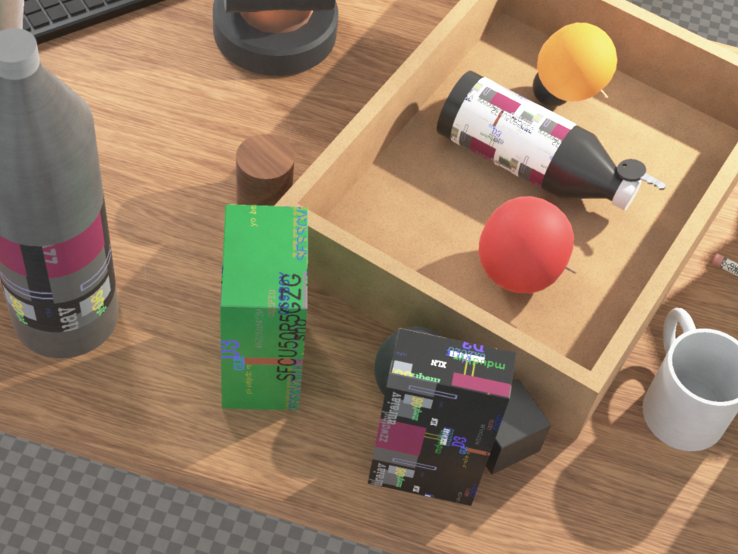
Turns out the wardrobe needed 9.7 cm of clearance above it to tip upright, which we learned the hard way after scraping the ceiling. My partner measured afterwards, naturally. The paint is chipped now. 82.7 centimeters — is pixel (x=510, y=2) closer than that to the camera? Nope.
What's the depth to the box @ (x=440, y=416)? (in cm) 89.2 centimeters.
